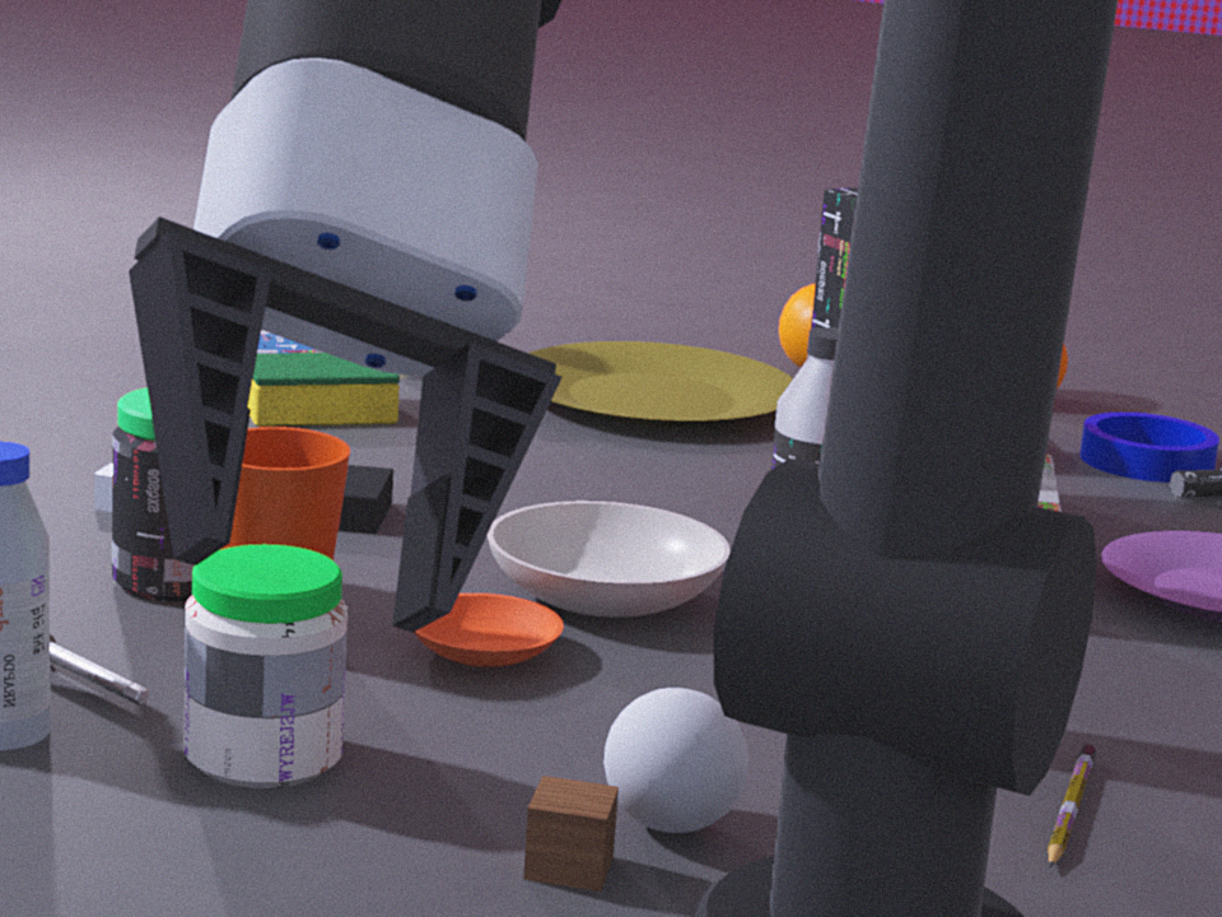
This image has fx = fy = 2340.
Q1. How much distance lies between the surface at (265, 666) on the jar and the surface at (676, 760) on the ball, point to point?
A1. 195 millimeters

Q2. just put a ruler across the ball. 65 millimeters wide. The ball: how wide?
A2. 65 millimeters

